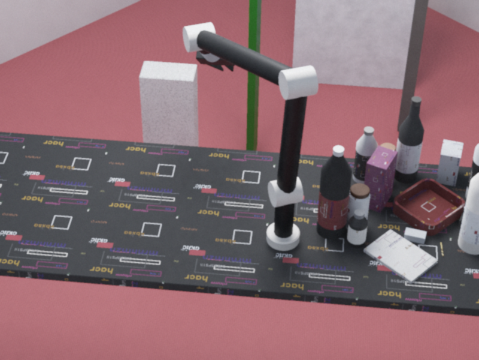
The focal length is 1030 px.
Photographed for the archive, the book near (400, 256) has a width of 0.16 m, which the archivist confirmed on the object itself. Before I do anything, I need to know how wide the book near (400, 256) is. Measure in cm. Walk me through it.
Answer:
Physical size: about 16.0 cm (given)
Answer: 16.0 cm
